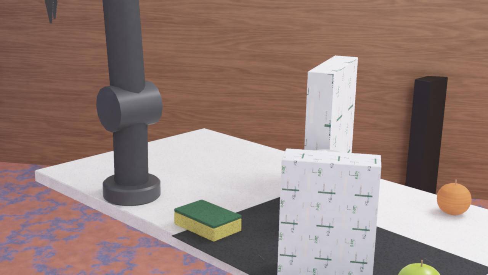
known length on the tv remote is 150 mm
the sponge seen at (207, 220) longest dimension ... 126 mm.
